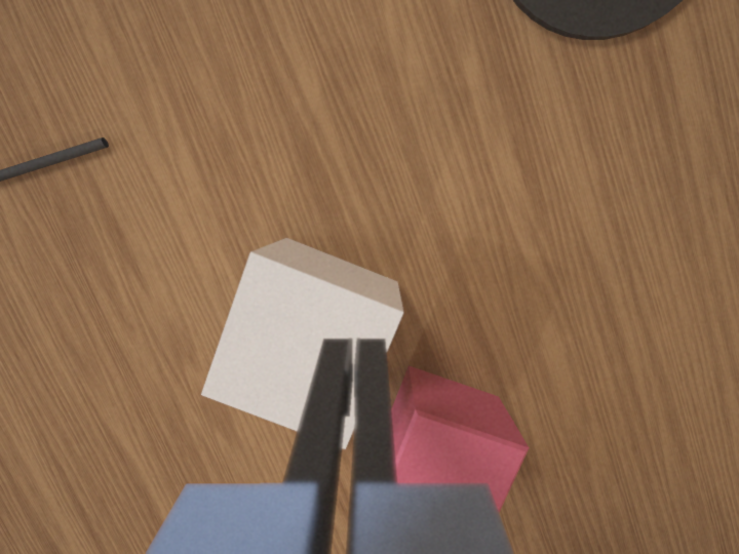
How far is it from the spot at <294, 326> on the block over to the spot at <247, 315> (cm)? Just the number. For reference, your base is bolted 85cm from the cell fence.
1.6

